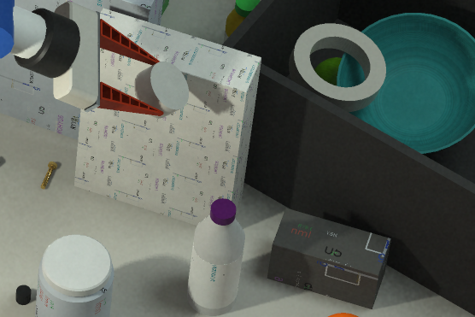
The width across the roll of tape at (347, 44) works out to 0.12 m.
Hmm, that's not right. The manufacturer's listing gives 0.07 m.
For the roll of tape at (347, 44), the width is 0.07 m.
